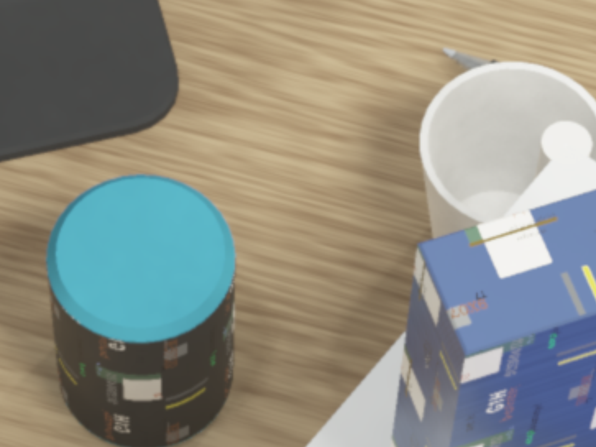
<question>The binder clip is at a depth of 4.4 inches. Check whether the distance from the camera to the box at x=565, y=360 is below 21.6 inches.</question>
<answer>no</answer>
